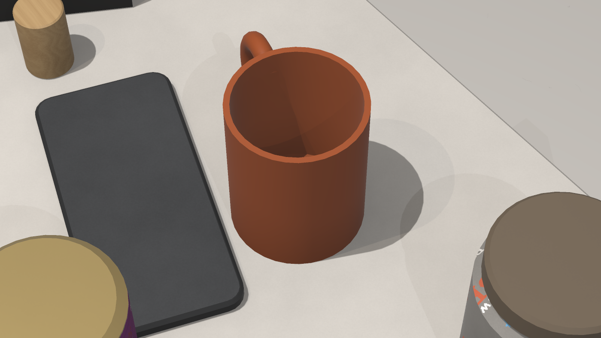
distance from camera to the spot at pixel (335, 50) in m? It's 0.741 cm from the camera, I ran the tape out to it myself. That 0.741 cm doesn't fit this picture. I'd estimate 0.741 meters.
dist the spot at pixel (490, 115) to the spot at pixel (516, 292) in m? 0.194 meters
